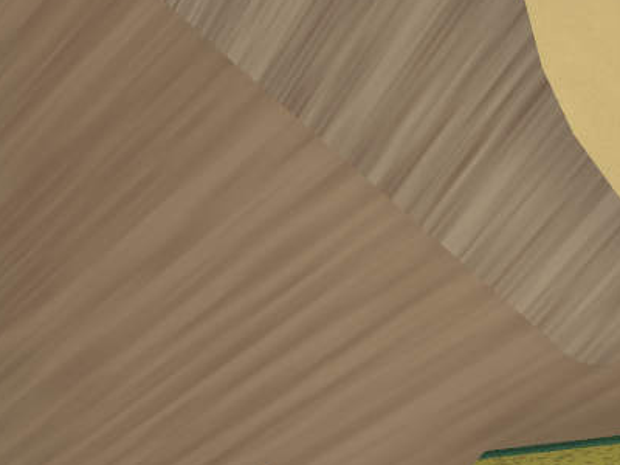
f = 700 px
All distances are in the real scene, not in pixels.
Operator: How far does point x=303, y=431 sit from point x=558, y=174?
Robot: 11.2 cm
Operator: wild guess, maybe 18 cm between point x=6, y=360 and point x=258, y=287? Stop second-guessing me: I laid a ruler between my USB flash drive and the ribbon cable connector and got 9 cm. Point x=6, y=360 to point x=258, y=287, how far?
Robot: 12.3 cm
